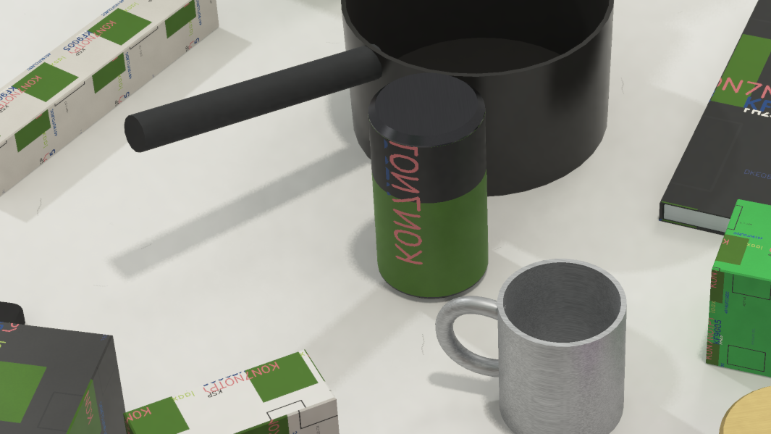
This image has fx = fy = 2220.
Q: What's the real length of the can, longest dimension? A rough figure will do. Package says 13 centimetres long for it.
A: The true length of the can, not its pixel size, is 13 centimetres.
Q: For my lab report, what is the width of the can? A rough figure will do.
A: For the can, the width is 6 centimetres.
